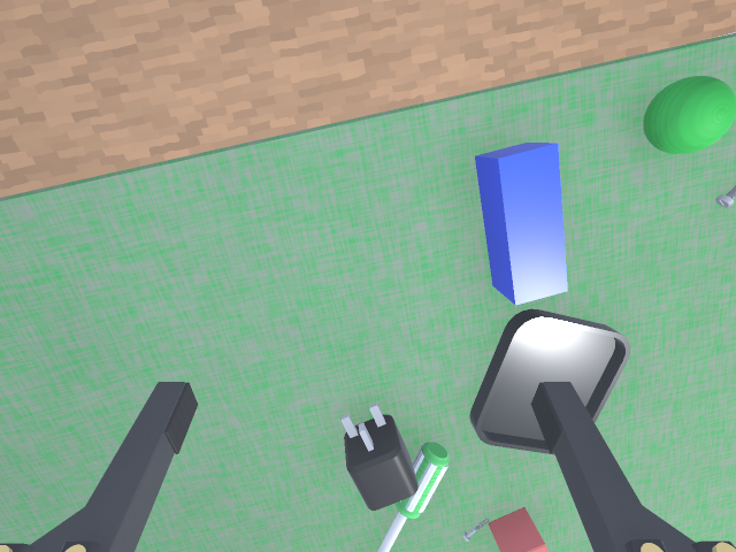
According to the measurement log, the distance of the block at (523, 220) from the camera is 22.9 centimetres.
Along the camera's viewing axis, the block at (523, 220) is 22.9 centimetres out.
